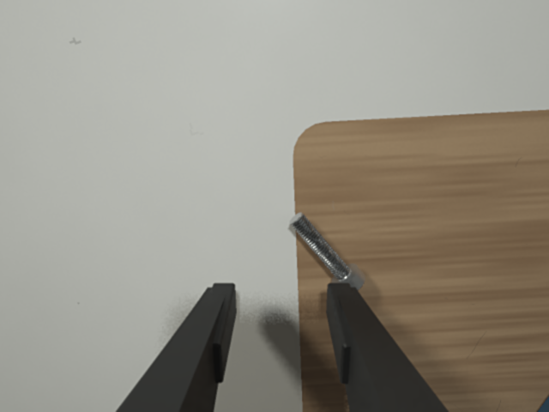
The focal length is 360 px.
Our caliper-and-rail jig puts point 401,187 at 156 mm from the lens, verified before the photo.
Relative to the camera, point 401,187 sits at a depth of 156 mm.
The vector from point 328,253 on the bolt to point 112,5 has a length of 127 mm.
